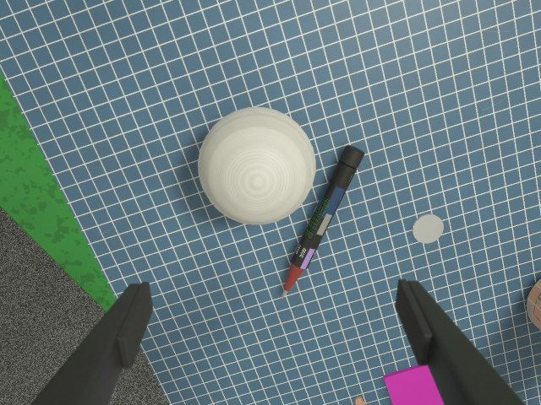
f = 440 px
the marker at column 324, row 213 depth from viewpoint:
28.5 centimeters
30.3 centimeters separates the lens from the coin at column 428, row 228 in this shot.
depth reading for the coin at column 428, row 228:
30.3 centimeters
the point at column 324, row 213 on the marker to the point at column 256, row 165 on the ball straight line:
8.2 centimeters
